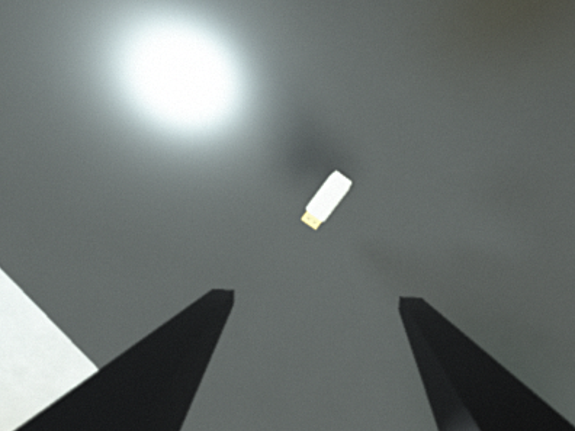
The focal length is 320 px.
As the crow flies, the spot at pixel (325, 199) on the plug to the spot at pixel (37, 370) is 168 cm.
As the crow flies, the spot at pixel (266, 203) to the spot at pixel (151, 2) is 16 cm.
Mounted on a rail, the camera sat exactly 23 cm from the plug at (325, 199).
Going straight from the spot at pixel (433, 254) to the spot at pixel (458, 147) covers 9 cm.
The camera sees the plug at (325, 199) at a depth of 23 cm.
